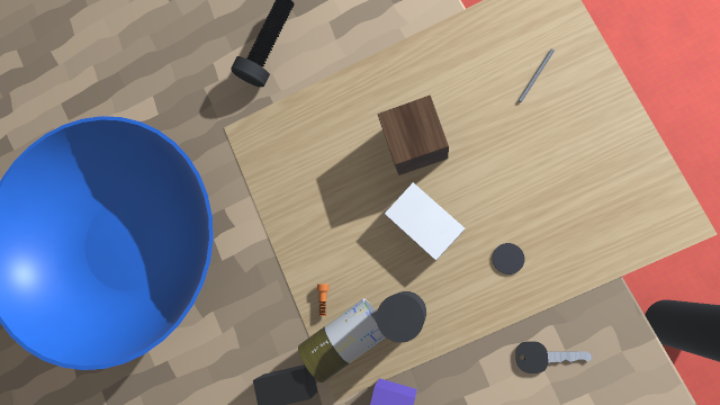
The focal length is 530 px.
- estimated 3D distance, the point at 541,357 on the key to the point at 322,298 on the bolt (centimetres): 16.9
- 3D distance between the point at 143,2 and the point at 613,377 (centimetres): 49.9
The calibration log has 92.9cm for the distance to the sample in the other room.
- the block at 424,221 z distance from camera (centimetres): 40
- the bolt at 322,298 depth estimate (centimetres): 41.5
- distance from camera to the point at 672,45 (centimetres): 113.5
